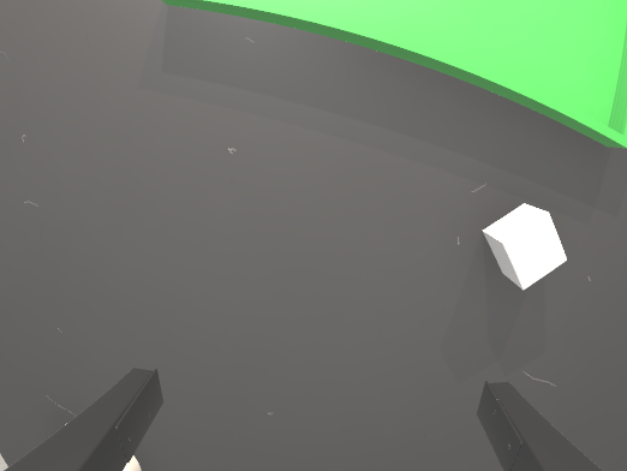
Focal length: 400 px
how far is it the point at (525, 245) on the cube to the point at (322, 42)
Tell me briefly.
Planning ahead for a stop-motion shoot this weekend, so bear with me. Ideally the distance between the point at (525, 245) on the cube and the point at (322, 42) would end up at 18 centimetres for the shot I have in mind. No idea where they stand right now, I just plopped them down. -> About 16.2 centimetres, straight-line.
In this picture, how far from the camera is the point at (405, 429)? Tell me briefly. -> Roughly 26.7 centimetres from the viewpoint.
